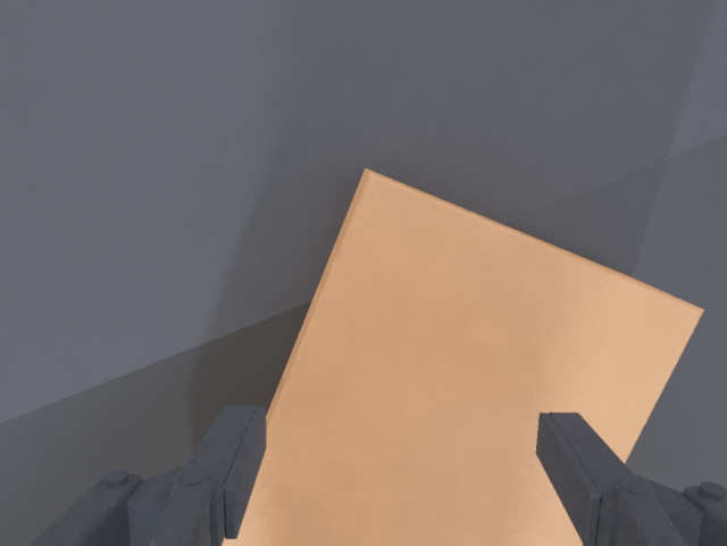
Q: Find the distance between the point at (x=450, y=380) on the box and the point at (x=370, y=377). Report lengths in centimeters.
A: 2.3 cm
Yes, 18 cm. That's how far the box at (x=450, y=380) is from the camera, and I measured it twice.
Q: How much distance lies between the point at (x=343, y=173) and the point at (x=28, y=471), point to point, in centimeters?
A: 16.2 cm
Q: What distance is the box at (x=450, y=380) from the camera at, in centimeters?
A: 18 cm
